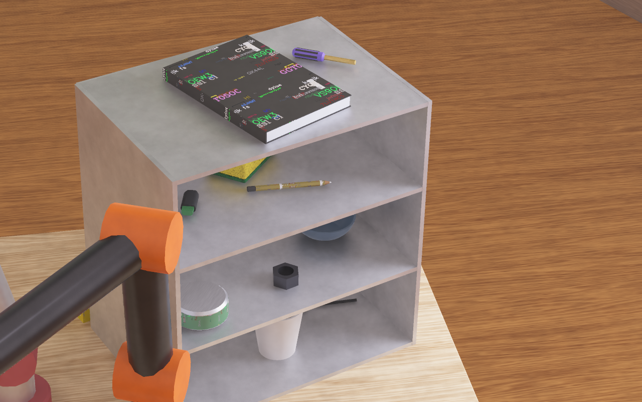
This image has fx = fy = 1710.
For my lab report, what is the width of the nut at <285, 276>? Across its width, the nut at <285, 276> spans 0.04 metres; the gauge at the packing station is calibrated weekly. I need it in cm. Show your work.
True span = 4.0 cm (as stated)
No estimate is needed, so the answer is 4.0 cm.
